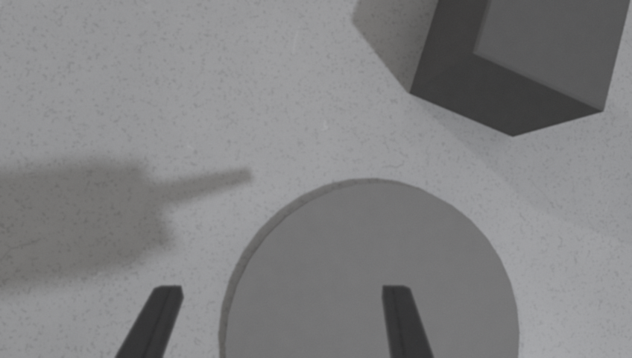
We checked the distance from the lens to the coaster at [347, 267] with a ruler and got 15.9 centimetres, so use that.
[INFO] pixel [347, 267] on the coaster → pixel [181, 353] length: 5.9 centimetres
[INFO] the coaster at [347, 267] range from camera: 15.9 centimetres
